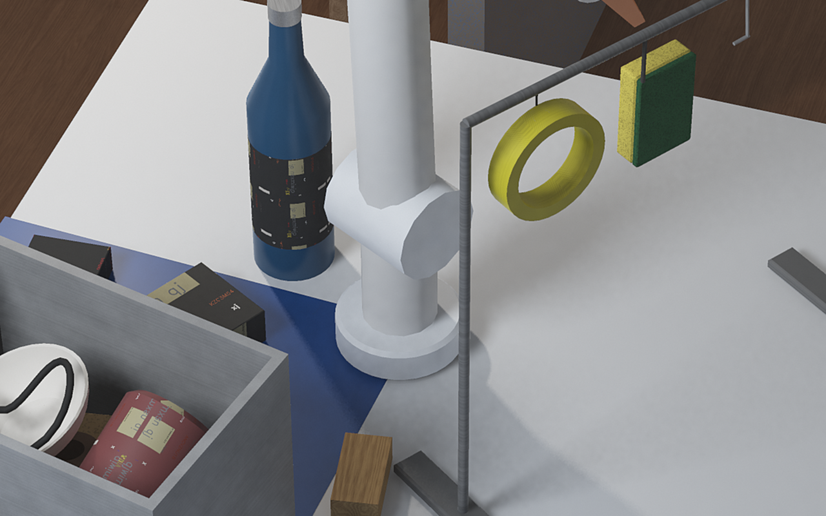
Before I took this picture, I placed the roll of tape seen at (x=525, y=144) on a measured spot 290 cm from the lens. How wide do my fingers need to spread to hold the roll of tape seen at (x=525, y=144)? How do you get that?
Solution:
Depth = 290.0 cm (given)
Opposite edges: (506, 207), (586, 111)
Apparent span = √((586 - 506)² + (207 - 111)²) = 125 px
Focal length ≈ 3360 px
Physical span = depth × apparent span / focal length = 290.0 × 125 / 3360 = 10.8 cm
